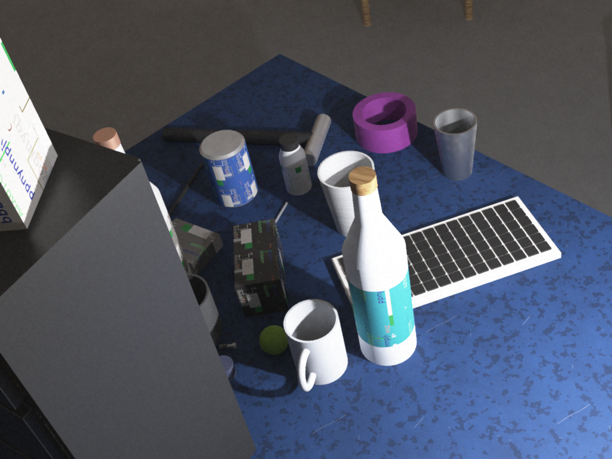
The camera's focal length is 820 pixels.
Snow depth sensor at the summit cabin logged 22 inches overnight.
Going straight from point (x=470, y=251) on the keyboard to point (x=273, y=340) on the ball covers 12 inches.
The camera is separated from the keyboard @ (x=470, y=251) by 46 inches.
